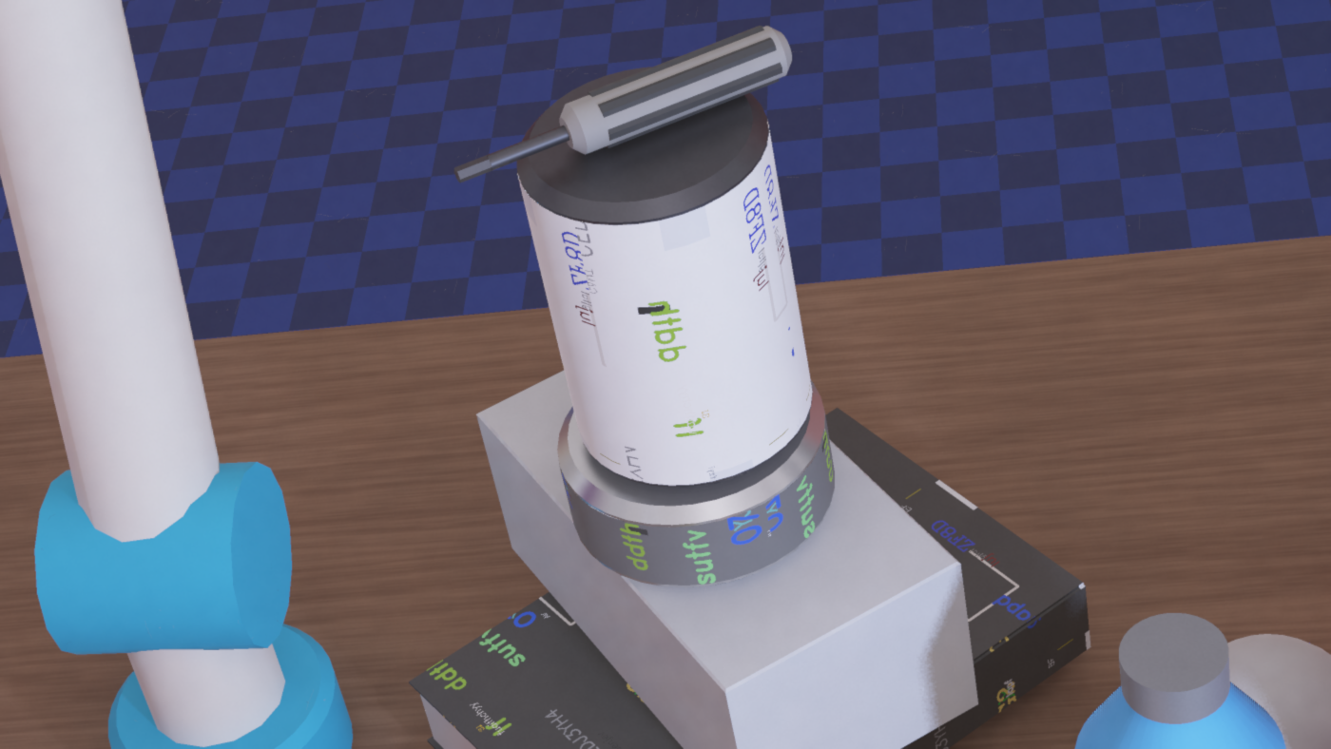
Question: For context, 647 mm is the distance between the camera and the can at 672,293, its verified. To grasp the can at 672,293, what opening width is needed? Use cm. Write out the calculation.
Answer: Depth ≈ 64.7 cm (from the question)
Opposite edges: (554, 330), (792, 274)
Size in the image = √((792 − 554)² + (330 − 274)²) = 244 px
Focal length ≈ 2810 px
Physical size = depth × size in the image ÷ focal length = 64.7 × 244 ÷ 2810 = 5.6 cm
